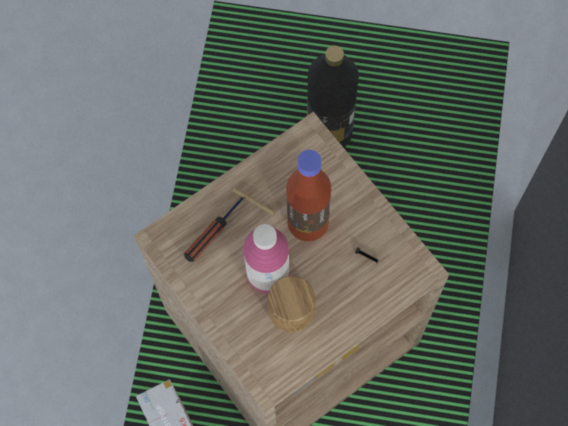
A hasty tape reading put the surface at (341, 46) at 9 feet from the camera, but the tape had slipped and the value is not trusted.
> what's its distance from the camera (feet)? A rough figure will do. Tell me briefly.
7 feet, roughly.
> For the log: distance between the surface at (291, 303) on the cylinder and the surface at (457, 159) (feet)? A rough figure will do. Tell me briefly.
It's about 2 feet.
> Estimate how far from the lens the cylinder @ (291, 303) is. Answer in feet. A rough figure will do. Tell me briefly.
Depth: 5 feet.
